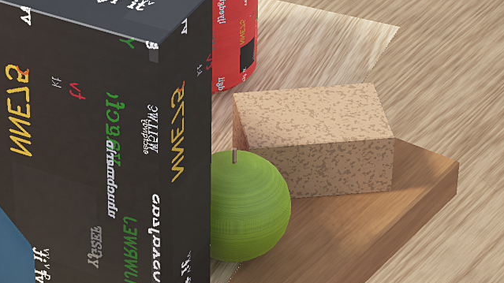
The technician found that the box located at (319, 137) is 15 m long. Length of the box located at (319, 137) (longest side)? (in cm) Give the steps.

15 m can't be right, so I'll go by the picture.
Depth ≈ 132.6 cm
Edge pixels: (235, 148), (394, 135)
Size in pixels = √((394 − 235)² + (148 − 135)²) = 160 px
Focal length ≈ 2100 px
Real size = depth × size in pixels / focal length = 132.6 × 160 / 2100 = 10.1 cm
